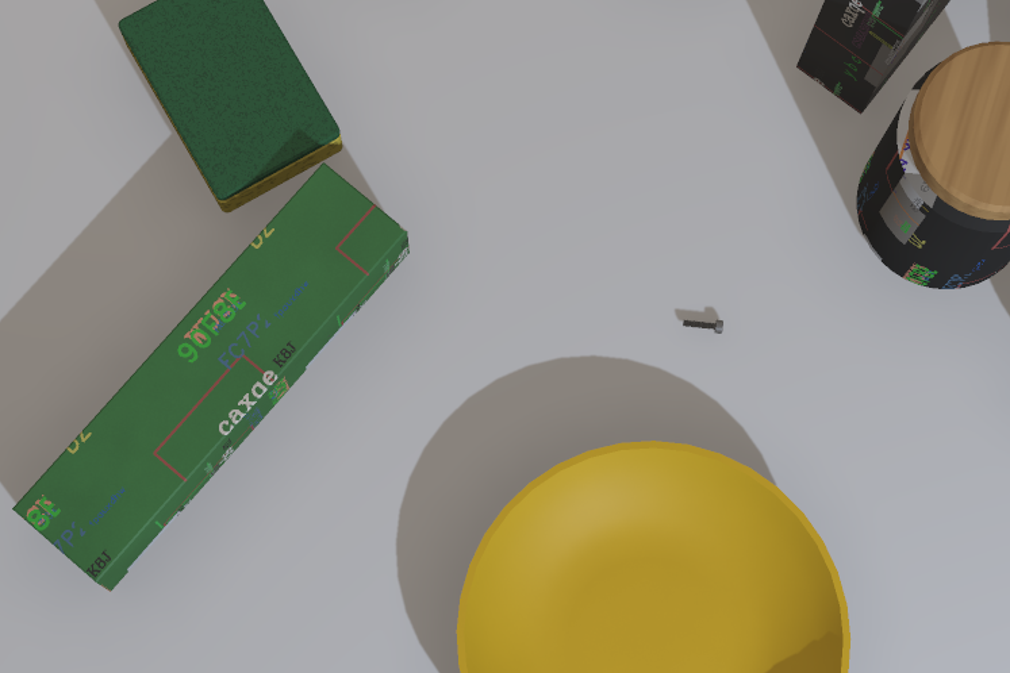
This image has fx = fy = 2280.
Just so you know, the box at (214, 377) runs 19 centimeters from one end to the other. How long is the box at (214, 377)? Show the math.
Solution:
True size = 19.0 cm (from the question)
So the length is 19.0 cm.
